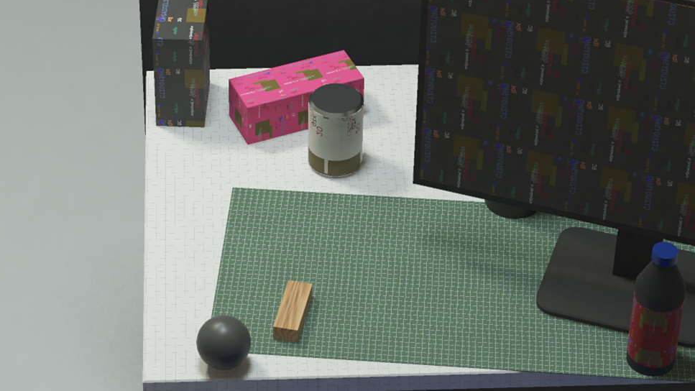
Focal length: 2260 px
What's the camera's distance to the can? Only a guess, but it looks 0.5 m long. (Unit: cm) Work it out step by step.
Real span ≈ 12.7 cm
Edges: (335, 177), (336, 83)
Span in pixels = √((336 − 335)² + (177 − 83)²) = 94 px
Depth = focal length × real span ÷ span in pixels = 2260 × 12.7 ÷ 94 = 305.3 cm
